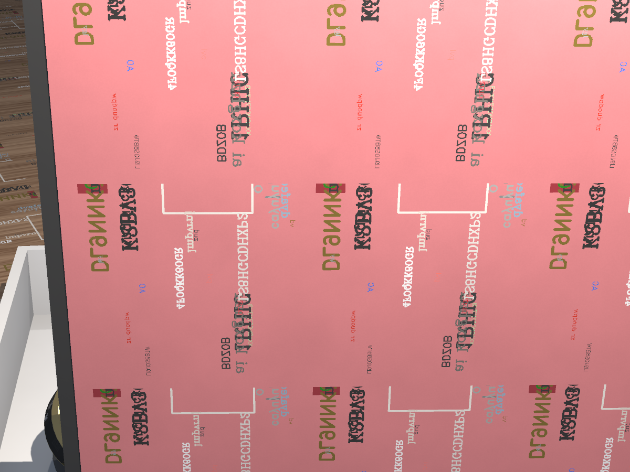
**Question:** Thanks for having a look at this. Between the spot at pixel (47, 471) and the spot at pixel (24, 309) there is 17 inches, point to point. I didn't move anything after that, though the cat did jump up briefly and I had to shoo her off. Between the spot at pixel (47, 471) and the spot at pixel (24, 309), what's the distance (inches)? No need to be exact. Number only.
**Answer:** 17

